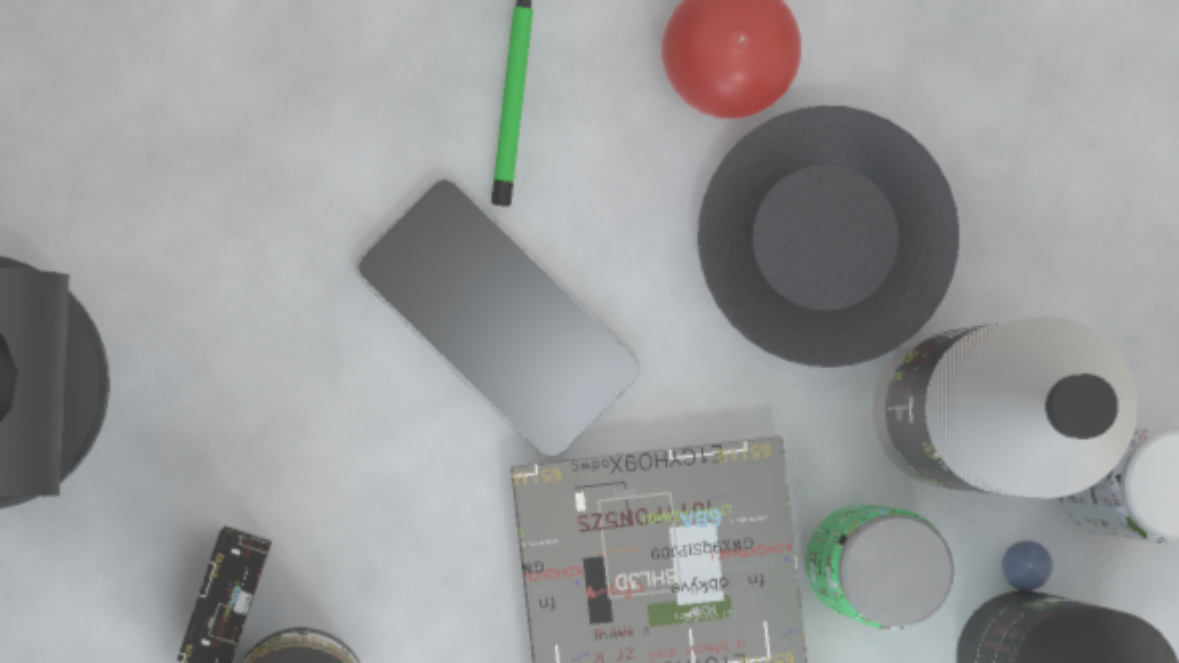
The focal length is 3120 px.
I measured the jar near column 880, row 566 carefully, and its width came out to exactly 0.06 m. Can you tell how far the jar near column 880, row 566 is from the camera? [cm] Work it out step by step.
True size = 6.0 cm (your figure)
Edge pixels: (879, 508), (879, 628)
Apparent size = 628 - 508 = 120 px
Depth = focal length × true size / apparent size = 3120 × 6.0 / 120 = 156.0 cm
